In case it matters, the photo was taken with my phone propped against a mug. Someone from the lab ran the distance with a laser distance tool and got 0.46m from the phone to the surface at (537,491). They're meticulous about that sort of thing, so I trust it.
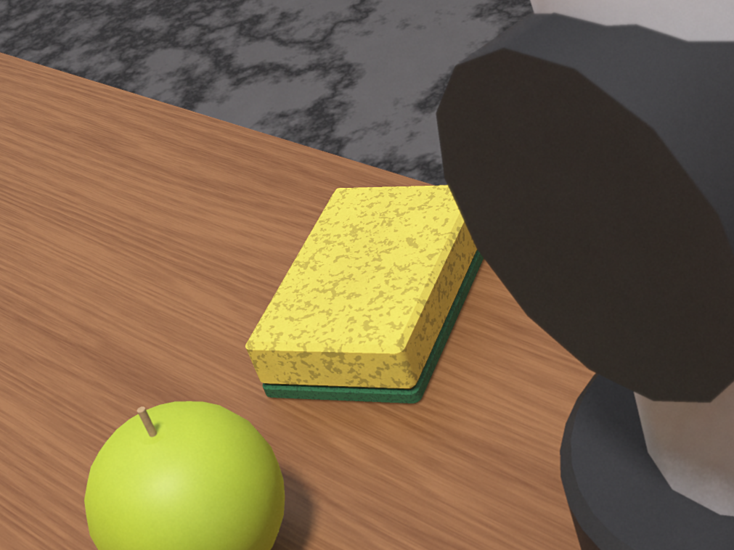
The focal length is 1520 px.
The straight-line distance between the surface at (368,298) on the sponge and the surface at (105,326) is 0.13m.
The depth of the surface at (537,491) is 0.46m.
